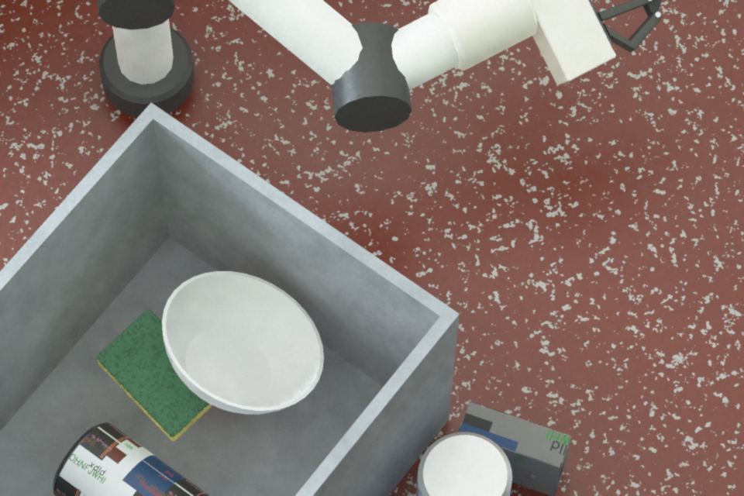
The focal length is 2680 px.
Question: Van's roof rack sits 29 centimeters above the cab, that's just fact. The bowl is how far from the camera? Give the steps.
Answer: Actual size ~ 13.3 cm
Endpoints: (181, 283), (298, 400)
Apparent size = sqrt((298 - 181)**2 + (400 - 283)**2) = 165 px
Distance from the camera = focal length * actual size / apparent size = 2680 * 13.3 / 165 = 216.0 cm
